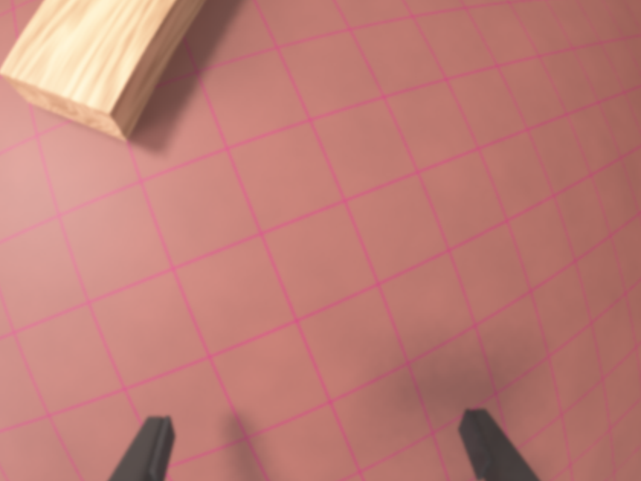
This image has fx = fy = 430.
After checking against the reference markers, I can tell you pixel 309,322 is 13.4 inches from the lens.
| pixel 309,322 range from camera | 13.4 inches |
